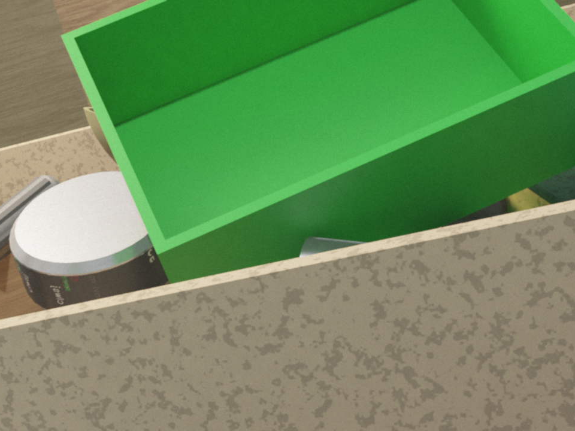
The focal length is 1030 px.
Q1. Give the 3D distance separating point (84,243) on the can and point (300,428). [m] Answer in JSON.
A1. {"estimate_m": 0.182}

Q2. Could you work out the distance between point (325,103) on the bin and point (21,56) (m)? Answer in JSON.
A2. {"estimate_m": 3.188}

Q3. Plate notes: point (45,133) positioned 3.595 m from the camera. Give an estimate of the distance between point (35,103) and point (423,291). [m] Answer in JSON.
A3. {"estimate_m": 3.38}

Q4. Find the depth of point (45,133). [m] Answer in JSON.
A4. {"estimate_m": 3.595}

